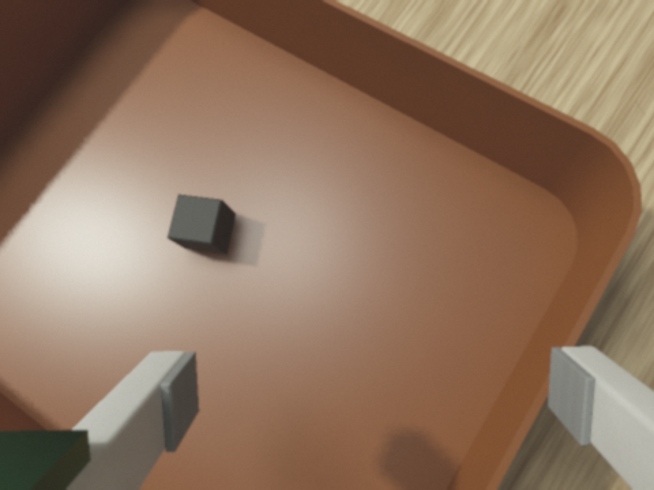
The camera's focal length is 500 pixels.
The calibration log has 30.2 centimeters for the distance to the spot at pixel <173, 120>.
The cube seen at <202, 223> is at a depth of 25.6 centimeters.
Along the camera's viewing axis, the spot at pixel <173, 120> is 30.2 centimeters out.
